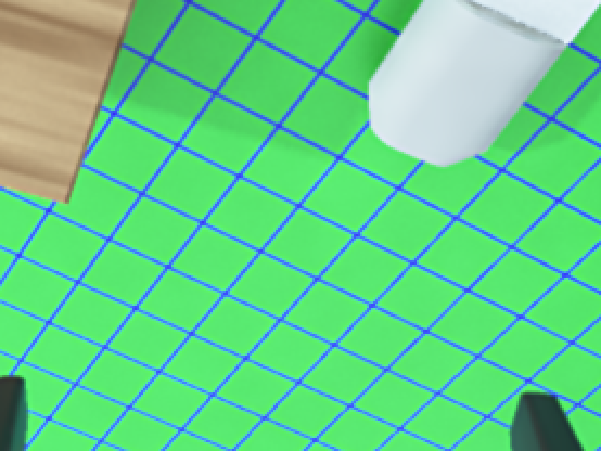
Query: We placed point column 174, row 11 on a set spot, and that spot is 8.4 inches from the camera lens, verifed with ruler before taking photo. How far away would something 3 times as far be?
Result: It works out to 25.2 inches.
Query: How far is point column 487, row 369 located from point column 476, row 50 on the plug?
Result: Straight line: 3.6 inches.
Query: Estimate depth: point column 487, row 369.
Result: The depth is 10.7 inches.
